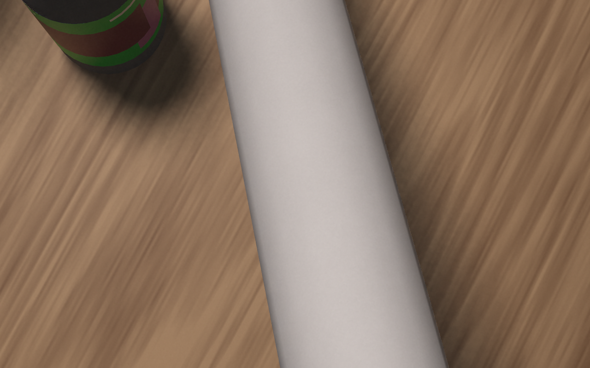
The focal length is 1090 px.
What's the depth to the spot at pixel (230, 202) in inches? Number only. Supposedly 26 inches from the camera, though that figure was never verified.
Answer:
19.2
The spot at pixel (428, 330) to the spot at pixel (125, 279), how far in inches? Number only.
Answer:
9.3
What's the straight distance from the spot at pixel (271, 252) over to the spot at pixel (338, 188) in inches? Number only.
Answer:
1
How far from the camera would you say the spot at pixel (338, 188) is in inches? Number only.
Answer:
11.3
